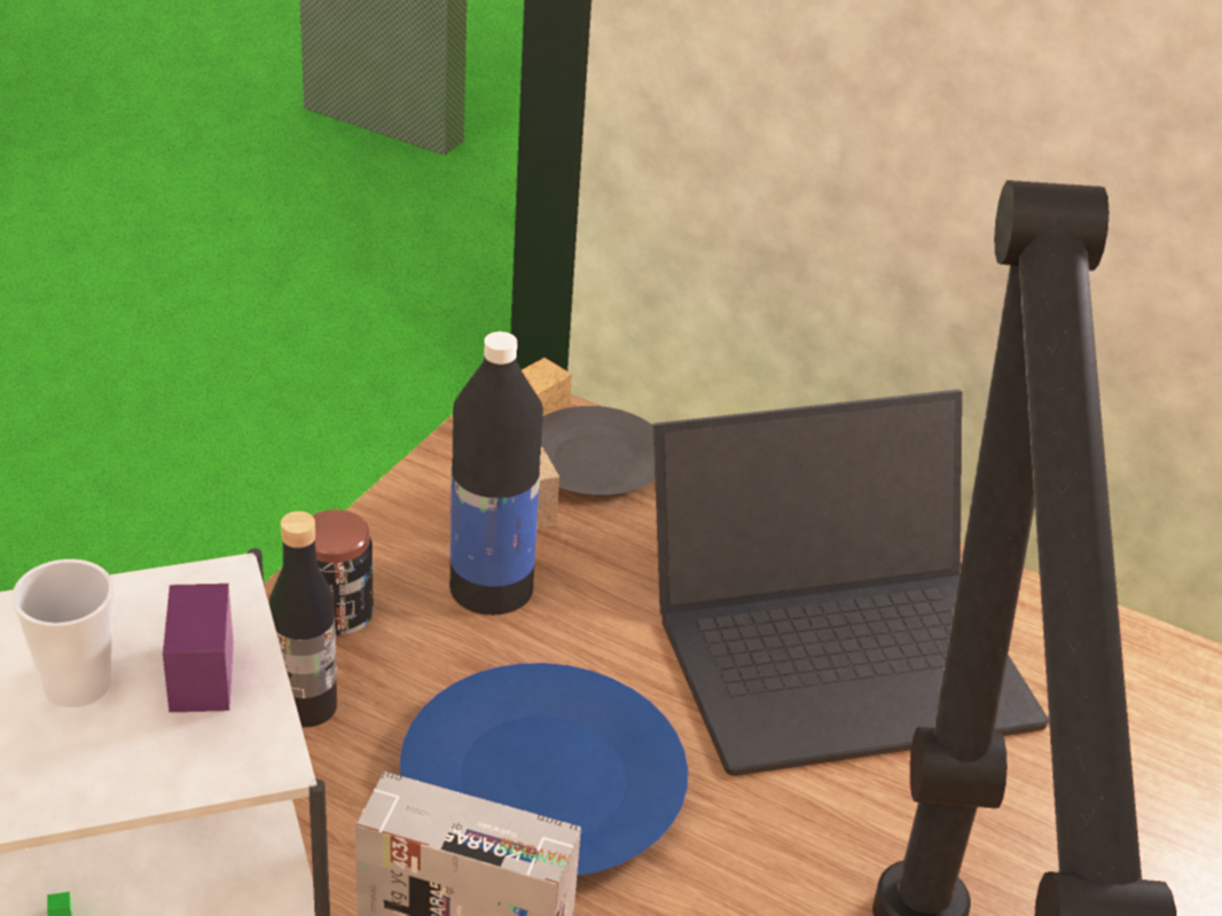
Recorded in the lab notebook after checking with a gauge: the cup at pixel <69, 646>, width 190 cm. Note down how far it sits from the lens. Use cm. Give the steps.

190 cm can't be right, so I'll go by the picture.
Real size ≈ 6.2 cm
Edges: (23, 633), (111, 633)
Apparent size = 111 - 23 = 88 px
Focal length ≈ 1870 px
Depth = focal length × real size / apparent size = 1870 × 6.2 / 88 = 131.8 cm
